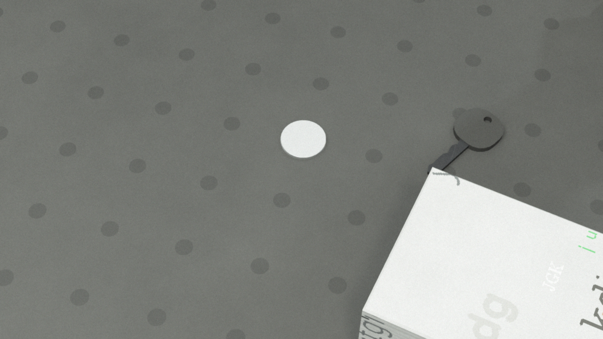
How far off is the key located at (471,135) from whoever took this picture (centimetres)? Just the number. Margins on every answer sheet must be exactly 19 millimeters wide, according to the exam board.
46.2
